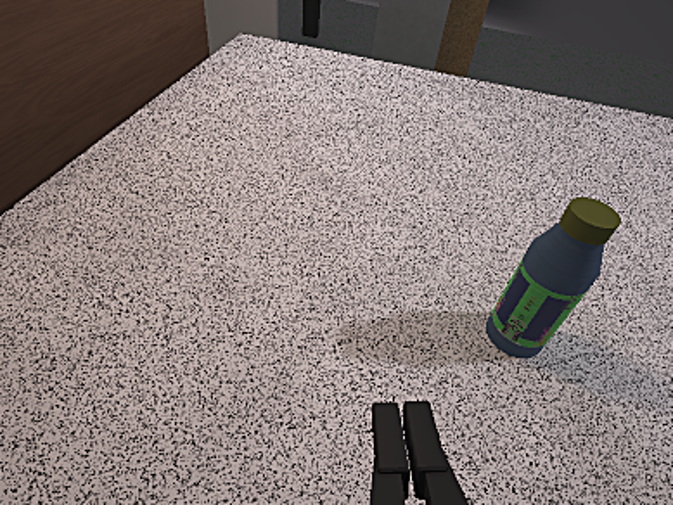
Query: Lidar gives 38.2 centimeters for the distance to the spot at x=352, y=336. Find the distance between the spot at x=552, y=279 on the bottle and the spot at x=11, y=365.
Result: 42.4 centimeters.
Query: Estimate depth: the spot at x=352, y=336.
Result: 38.2 centimeters.
